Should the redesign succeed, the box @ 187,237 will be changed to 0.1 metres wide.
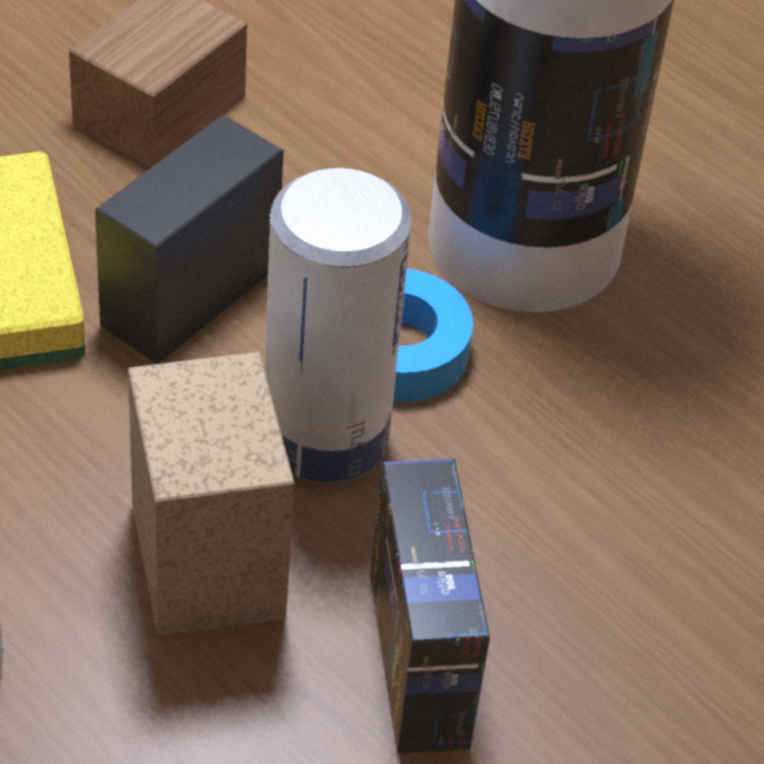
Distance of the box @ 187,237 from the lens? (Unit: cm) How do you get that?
Real size: about 10.2 cm
Opposite edges: (99, 308), (283, 160)
Size in pixels = sqrt((283 - 99)^2 + (308 - 160)^2) = 236 px
Focal length: about 2160 px
Depth = focal length * real size / size in pixels = 2160 * 10.2 / 236 = 93.4 cm
